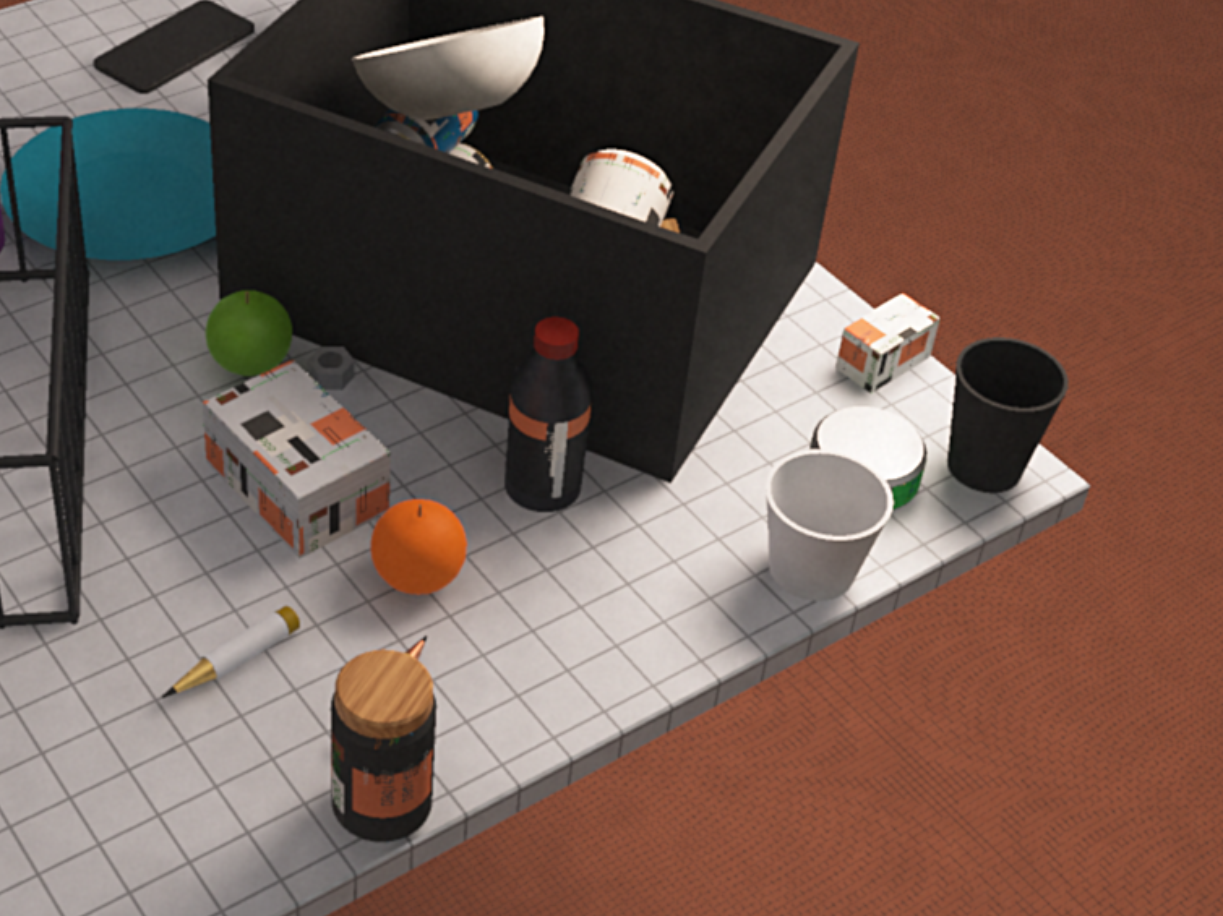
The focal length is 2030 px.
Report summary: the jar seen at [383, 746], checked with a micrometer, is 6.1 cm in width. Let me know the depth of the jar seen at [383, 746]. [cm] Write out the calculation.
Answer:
Actual size ≈ 6.1 cm (as stated)
Opposite edges: (331, 746), (433, 746)
Size in the image = 433 − 331 = 102 px
Depth = focal length × actual size ÷ size in the image = 2030 × 6.1 ÷ 102 = 121.4 cm
